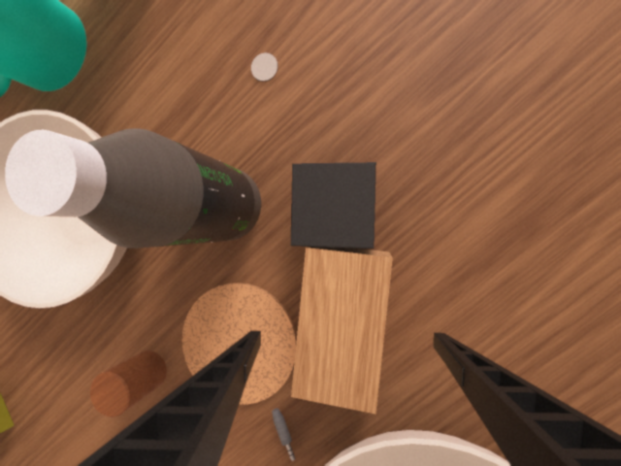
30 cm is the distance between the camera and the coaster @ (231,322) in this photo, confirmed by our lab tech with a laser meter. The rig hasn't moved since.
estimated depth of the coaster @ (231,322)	30 cm
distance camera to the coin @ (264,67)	29.4 cm
